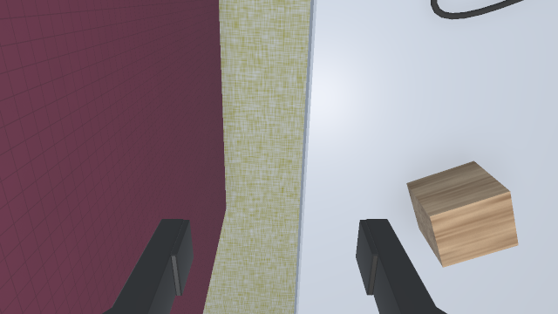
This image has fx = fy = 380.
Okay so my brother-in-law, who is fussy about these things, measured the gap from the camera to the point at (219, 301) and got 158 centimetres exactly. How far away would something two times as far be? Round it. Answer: 316 centimetres.
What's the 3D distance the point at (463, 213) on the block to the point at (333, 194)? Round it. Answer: Around 12 centimetres.
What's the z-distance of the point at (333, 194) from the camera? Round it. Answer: Around 38 centimetres.
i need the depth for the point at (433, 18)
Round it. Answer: Around 31 centimetres.
